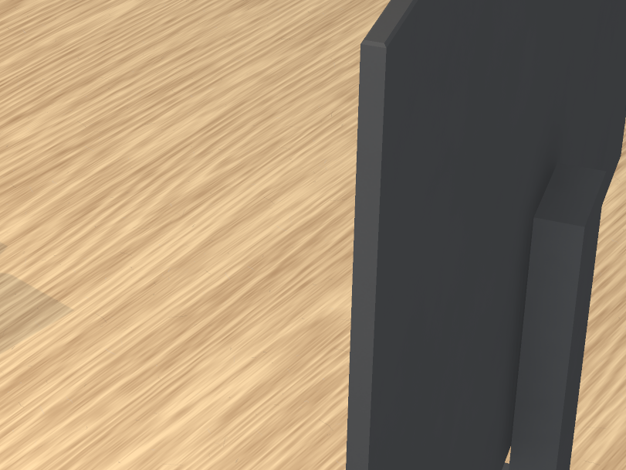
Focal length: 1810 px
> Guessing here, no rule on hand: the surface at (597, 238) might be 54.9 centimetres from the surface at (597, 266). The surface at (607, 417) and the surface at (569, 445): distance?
Roughly 20.7 centimetres.
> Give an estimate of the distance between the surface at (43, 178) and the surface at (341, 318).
Around 29.8 centimetres.
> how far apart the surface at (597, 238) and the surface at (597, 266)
~41.7 centimetres
